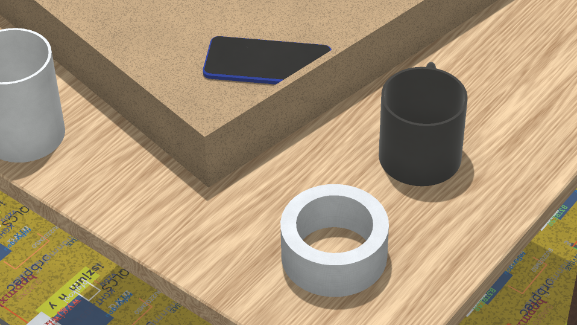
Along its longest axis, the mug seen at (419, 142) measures 0.13 metres.
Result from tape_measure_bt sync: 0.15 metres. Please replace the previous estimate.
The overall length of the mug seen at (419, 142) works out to 0.15 metres.
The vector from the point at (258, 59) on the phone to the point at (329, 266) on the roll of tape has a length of 0.41 metres.
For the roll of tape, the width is 0.12 metres.
